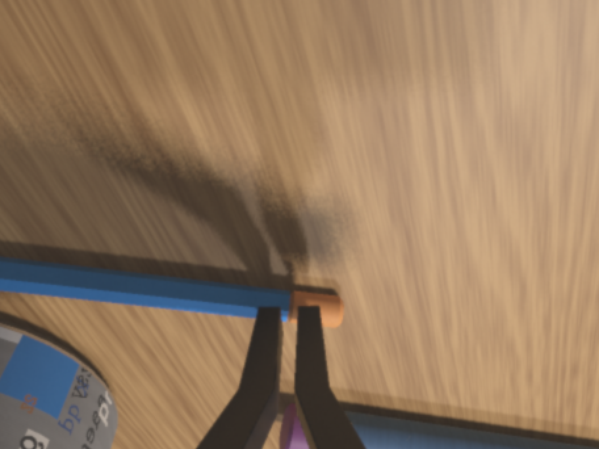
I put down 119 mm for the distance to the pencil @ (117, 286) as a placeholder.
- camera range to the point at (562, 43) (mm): 92
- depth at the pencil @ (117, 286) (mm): 123
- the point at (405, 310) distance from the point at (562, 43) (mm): 70
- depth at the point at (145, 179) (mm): 112
